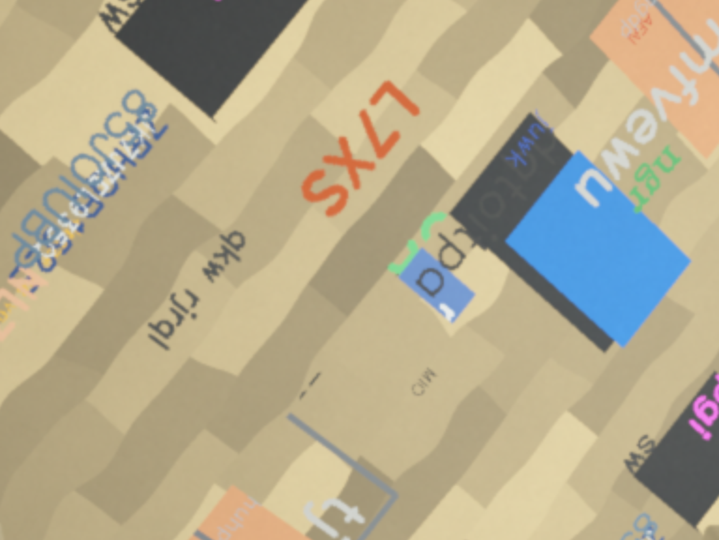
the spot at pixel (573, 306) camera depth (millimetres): 290
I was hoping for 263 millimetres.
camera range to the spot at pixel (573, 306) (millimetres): 290
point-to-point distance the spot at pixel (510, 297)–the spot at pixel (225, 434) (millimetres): 108
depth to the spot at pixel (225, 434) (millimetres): 262
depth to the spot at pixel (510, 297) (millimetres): 283
